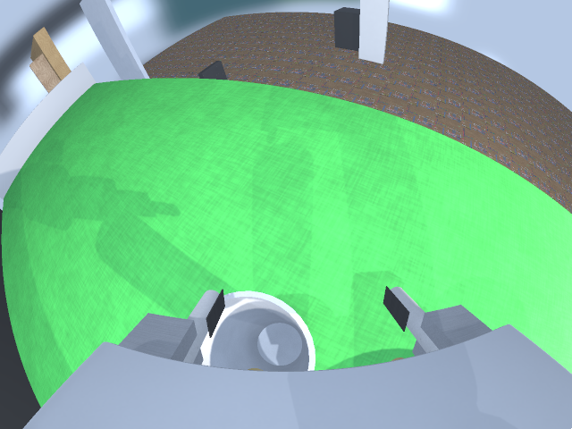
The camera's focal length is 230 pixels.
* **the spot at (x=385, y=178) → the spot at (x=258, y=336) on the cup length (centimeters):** 22.8
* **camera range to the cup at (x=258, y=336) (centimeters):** 19.5
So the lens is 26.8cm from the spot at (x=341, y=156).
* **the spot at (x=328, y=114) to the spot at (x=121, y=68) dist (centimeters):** 240.8
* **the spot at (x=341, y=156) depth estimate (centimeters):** 26.8
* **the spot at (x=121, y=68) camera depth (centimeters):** 151.4
